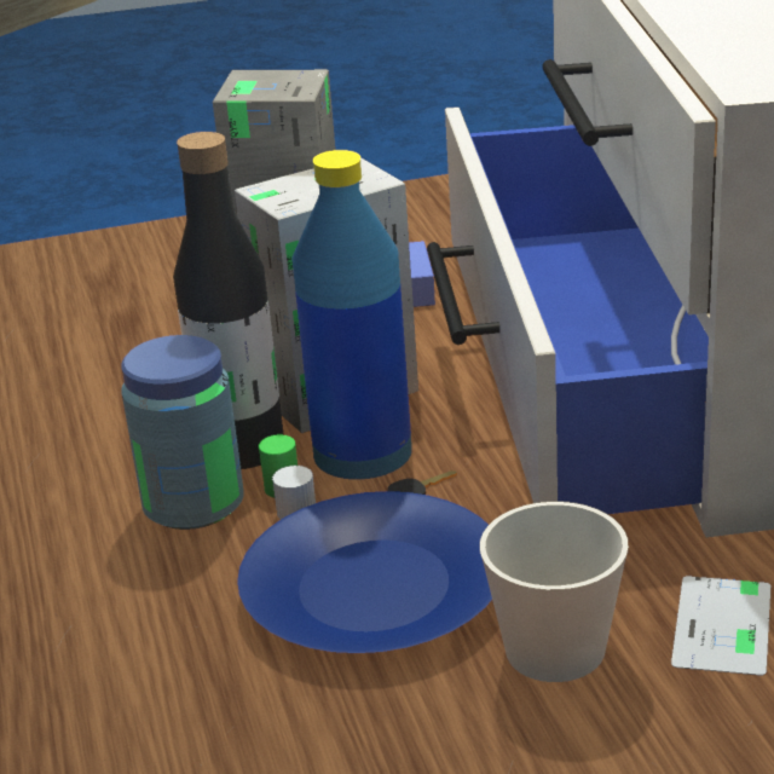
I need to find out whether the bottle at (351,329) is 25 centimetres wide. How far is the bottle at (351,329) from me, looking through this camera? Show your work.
Actual span: about 6.7 cm
Opposite edges: (299, 318), (401, 311)
Apparent span = sqrt((401 - 299)^2 + (318 - 311)^2) = 102 px
Focal length: about 1550 px
Depth = focal length * actual span / apparent span = 1550 * 6.7 / 102 = 101.8 cm
